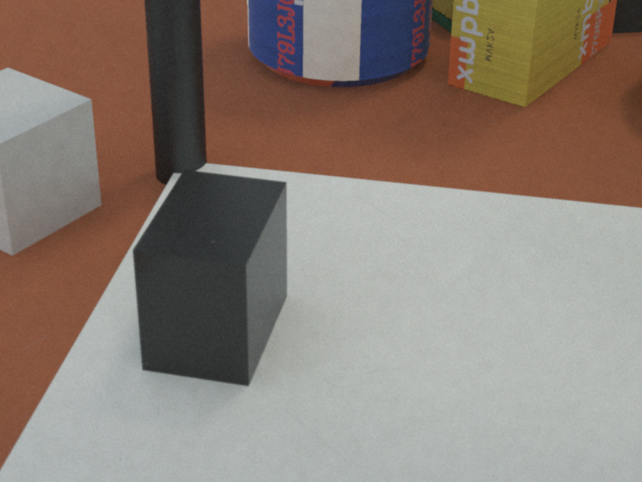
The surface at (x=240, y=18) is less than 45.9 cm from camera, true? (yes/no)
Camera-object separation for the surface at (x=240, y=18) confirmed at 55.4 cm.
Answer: No
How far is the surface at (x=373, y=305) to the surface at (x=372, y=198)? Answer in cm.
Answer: 6.1
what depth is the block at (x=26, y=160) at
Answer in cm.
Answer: 38.2
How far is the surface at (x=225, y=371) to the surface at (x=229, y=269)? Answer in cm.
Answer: 3.2
